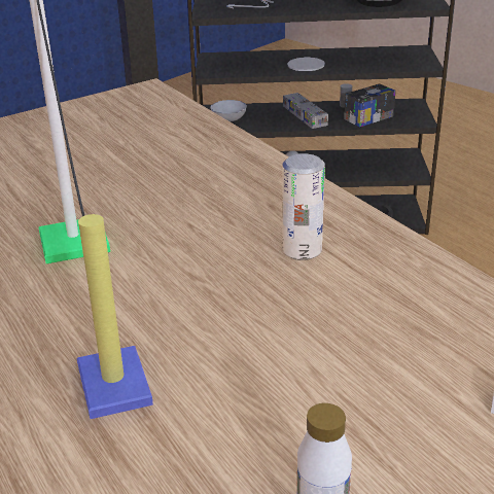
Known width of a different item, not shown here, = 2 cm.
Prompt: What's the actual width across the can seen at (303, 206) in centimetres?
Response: It measures about 5 cm.

